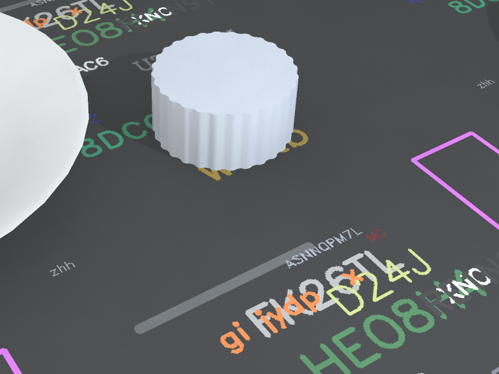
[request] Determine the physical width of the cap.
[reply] 57 millimetres.
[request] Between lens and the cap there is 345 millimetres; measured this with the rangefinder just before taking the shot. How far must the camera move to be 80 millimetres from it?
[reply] 265 millimetres.
